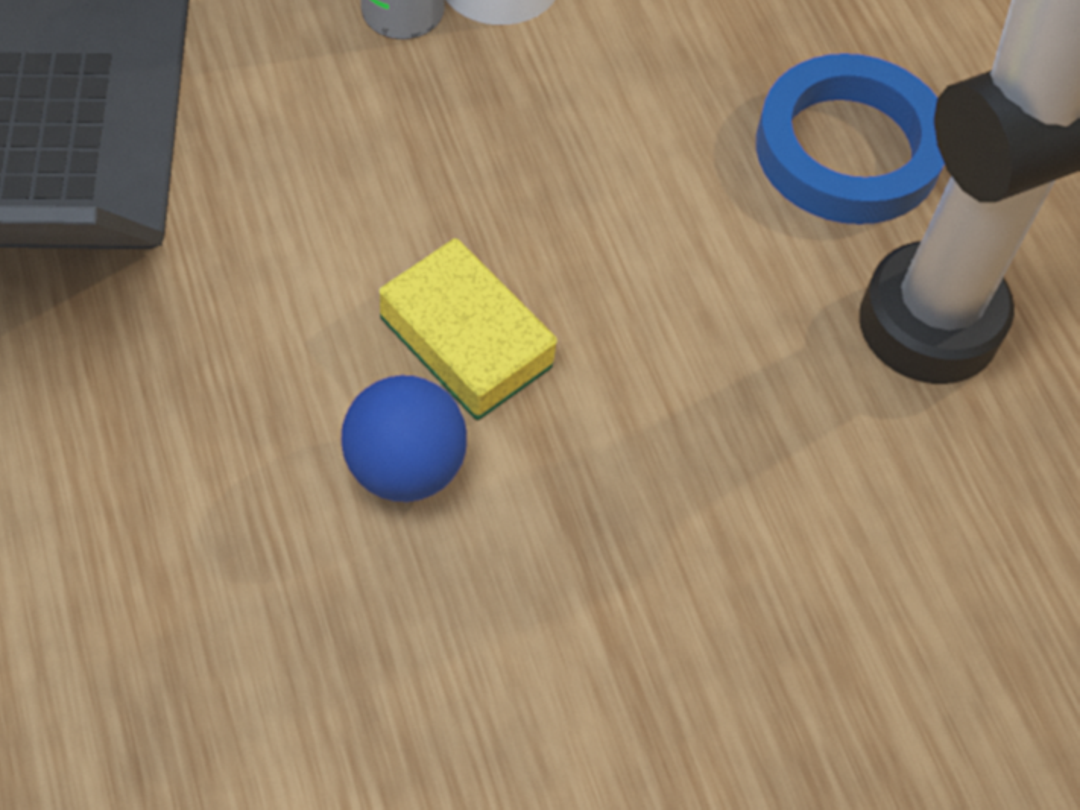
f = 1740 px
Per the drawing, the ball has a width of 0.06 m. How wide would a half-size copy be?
0.03 m
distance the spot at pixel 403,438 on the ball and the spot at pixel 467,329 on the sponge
About 0.09 m
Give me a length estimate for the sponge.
About 0.08 m
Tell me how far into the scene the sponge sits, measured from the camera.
About 0.88 m
